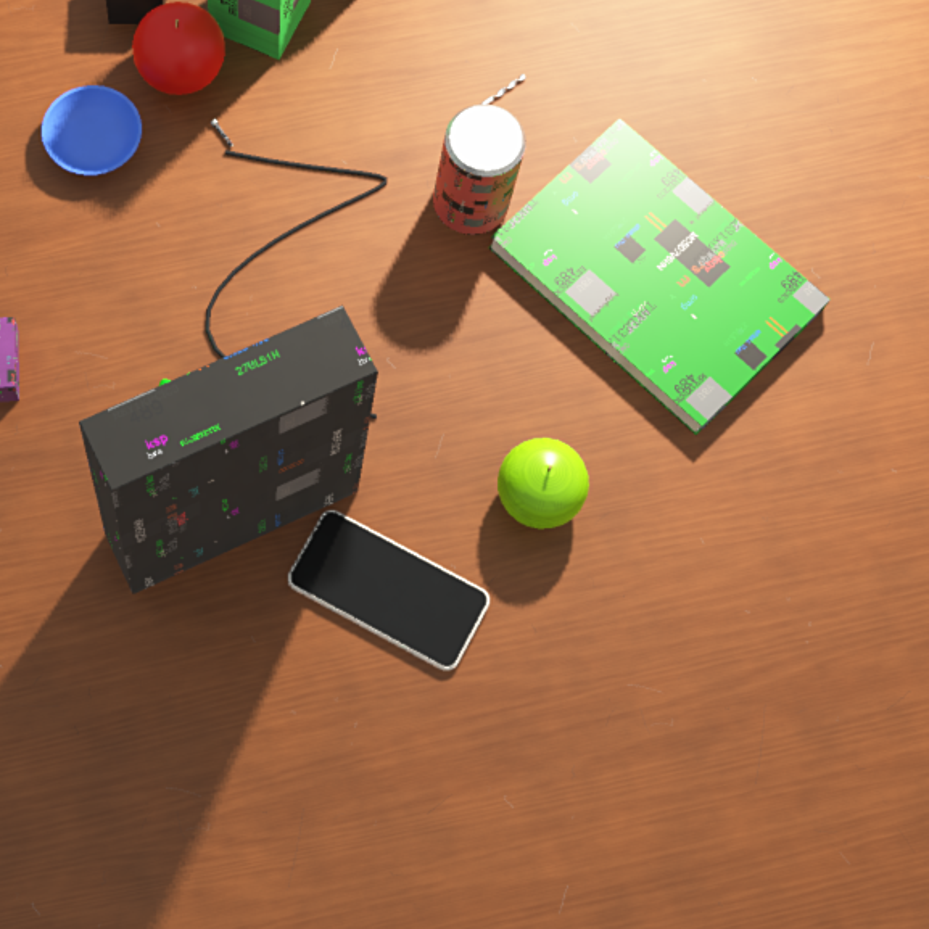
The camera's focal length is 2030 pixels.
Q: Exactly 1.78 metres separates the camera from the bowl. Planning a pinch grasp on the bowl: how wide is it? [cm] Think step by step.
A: Depth = 178.0 cm (given)
Opposite edges: (42, 130), (140, 130)
Apparent size = 140 - 42 = 98 px
Real size = depth * apparent size / focal length = 178.0 * 98 / 2030 = 8.6 cm
